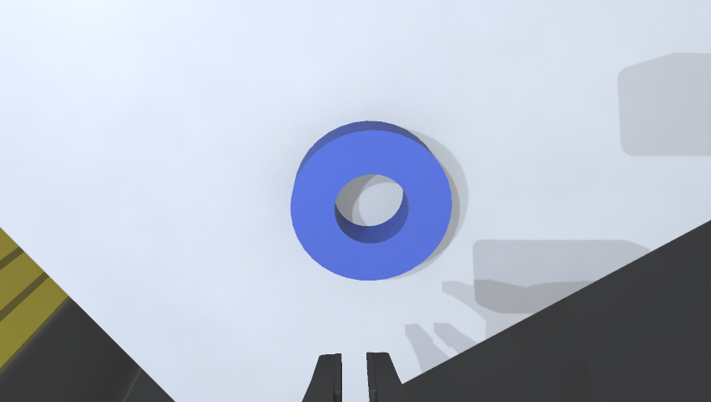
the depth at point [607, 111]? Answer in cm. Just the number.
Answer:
22.1
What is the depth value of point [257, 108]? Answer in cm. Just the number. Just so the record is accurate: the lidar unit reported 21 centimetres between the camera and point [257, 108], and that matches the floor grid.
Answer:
21
